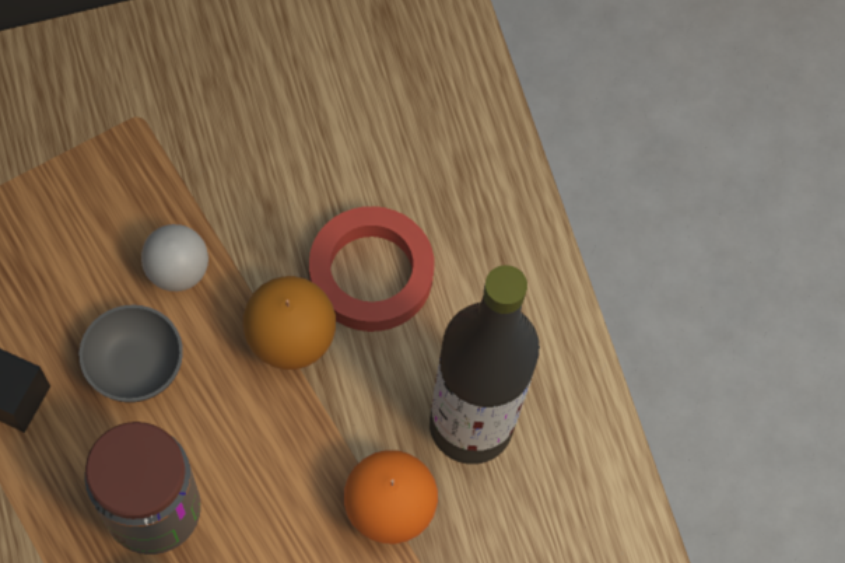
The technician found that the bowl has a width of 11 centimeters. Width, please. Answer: 11 centimeters
